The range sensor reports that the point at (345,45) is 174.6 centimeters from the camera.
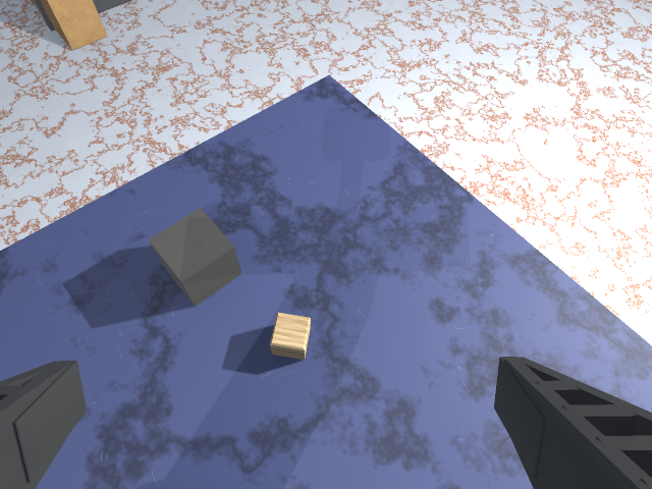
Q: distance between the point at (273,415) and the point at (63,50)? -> 179.1 centimeters
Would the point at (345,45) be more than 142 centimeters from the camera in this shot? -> Yes
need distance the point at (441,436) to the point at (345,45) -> 164.8 centimeters
